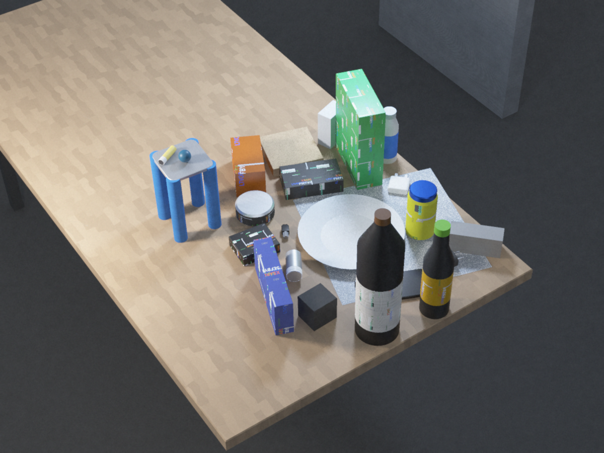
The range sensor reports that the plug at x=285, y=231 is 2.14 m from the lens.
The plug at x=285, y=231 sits 2.14 m from the camera.
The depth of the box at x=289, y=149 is 2.3 m.
